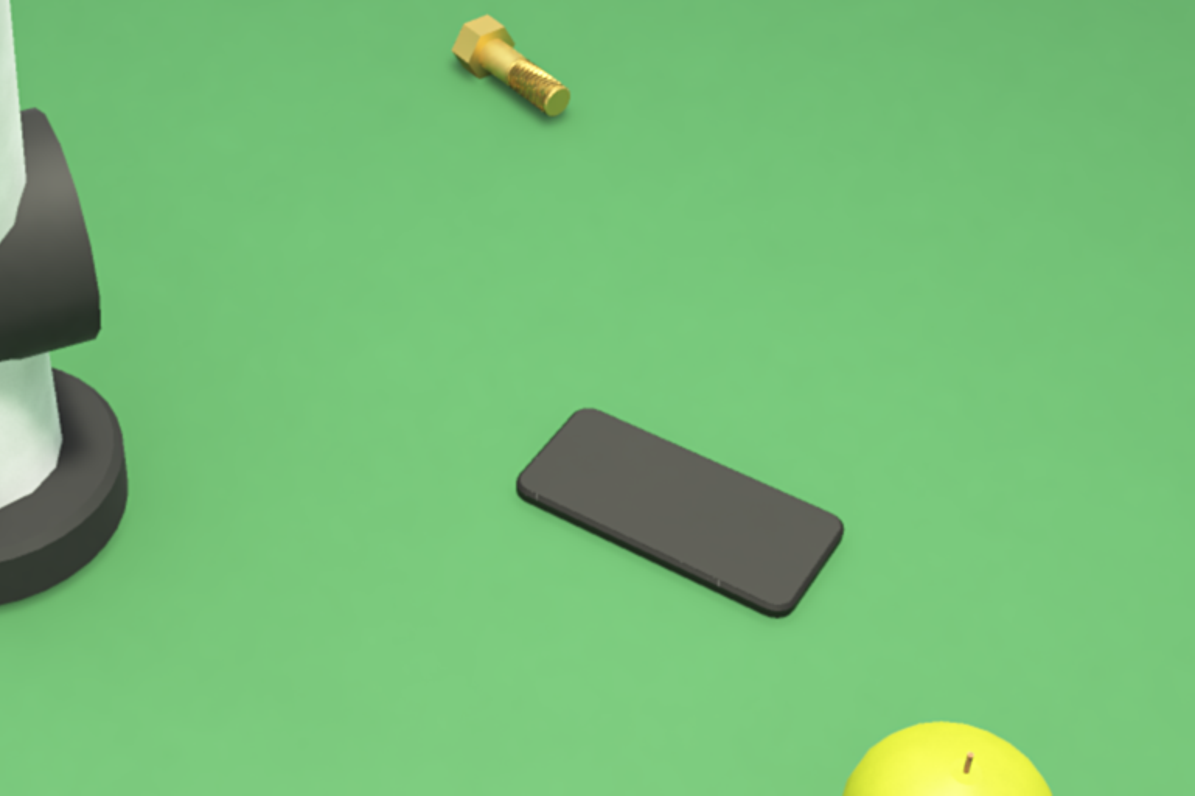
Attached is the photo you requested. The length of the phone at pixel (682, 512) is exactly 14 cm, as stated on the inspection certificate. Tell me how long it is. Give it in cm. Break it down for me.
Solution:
Real size = 14.0 cm (from the question)
No estimate is needed, so the answer is 14.0 cm.
